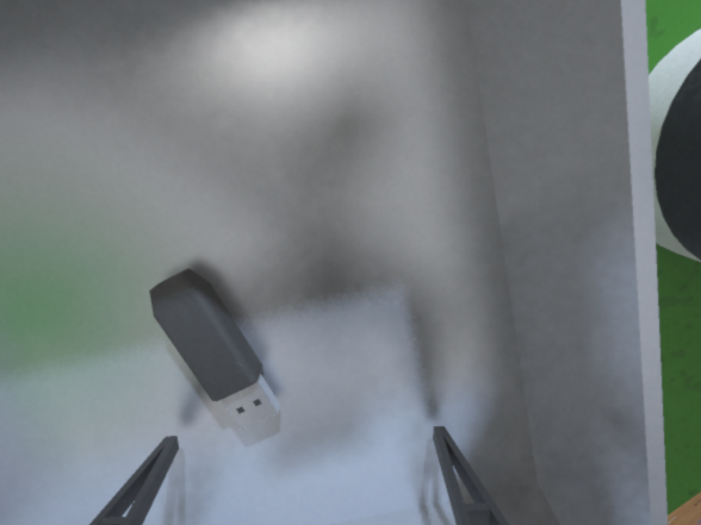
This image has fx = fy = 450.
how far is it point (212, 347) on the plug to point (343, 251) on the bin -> 4.2 centimetres.
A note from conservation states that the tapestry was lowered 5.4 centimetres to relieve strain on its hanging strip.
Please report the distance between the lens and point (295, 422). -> 13.3 centimetres.
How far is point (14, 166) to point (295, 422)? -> 9.9 centimetres.
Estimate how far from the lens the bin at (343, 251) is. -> 11.8 centimetres.
